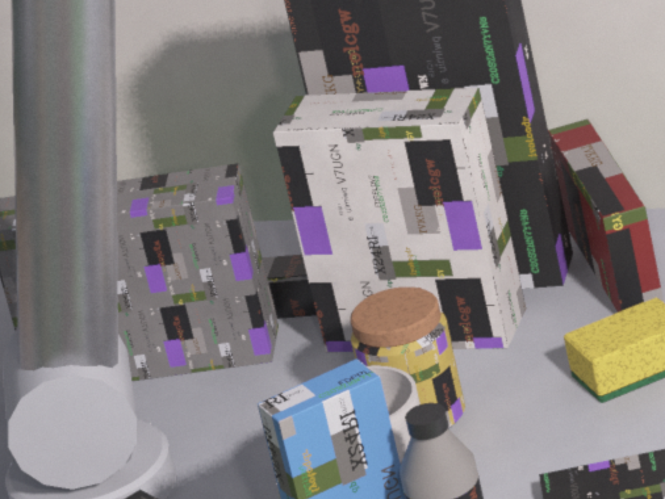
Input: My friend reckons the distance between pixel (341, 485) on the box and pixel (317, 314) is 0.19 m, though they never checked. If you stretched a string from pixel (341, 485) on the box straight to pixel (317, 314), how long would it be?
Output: 0.38 m
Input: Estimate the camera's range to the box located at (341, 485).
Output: 3.07 m
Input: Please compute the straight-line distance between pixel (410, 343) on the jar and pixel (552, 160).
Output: 0.28 m
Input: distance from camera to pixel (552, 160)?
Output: 3.46 m
